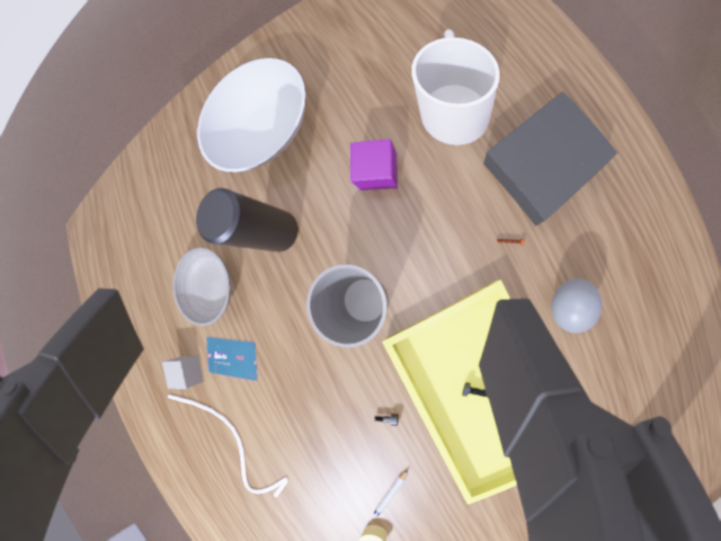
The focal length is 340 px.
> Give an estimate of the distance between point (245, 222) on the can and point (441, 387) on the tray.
~272 mm
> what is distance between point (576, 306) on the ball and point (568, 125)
~190 mm
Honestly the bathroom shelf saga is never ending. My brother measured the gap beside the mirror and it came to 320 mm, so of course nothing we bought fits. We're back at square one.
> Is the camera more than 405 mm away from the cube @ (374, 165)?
no
